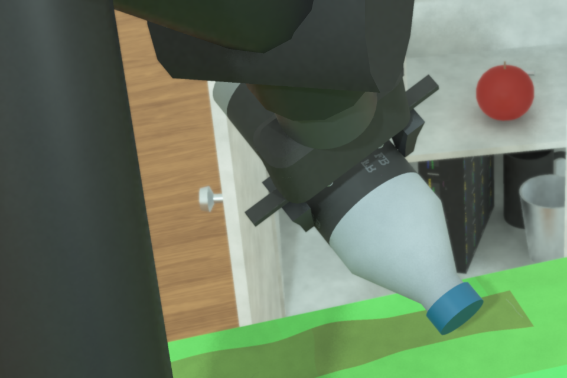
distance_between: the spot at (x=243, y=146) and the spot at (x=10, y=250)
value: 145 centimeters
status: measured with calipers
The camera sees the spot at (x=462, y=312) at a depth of 100 centimeters.
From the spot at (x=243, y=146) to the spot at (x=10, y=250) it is 145 centimeters.
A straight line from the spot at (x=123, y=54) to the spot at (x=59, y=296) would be 372 centimeters long.
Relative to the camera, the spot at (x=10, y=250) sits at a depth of 54 centimeters.
